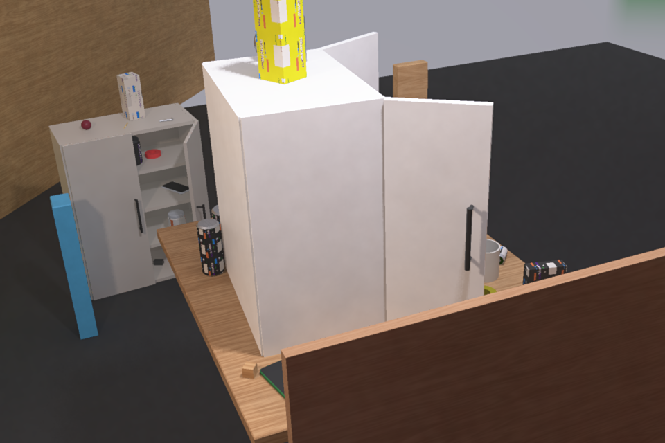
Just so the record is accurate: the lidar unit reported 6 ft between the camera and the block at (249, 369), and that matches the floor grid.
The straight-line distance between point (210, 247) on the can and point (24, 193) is 12 ft.
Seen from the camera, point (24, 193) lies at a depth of 18 ft.
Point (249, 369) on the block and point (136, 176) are 8 ft apart.
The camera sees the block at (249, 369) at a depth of 6 ft.
